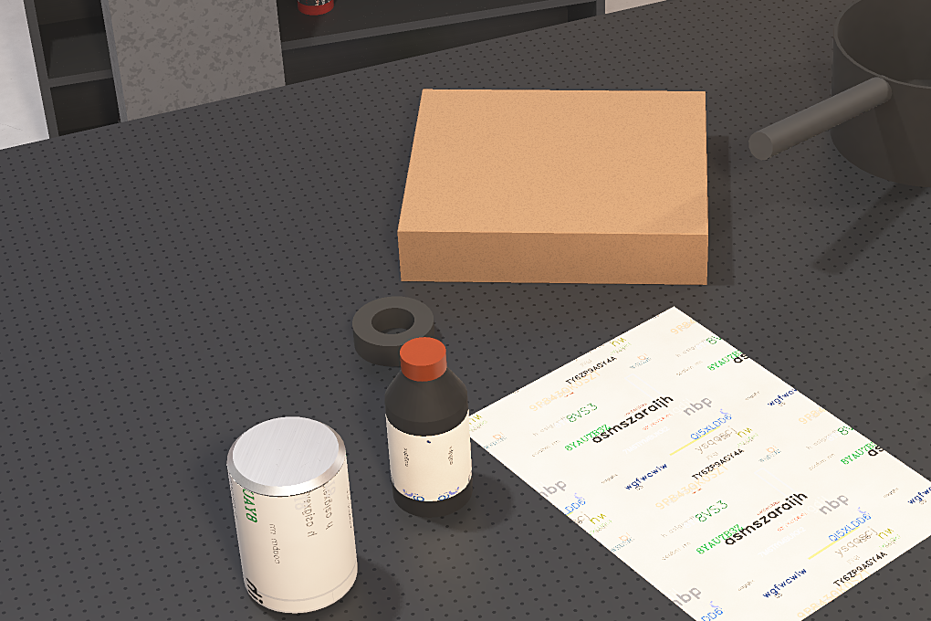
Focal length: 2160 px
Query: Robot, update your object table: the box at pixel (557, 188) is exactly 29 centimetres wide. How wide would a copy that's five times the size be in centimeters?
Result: 145 centimetres
